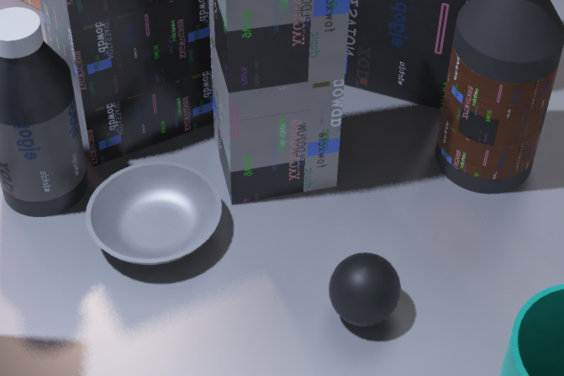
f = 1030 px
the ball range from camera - 586 millimeters
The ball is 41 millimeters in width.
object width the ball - 41 millimeters
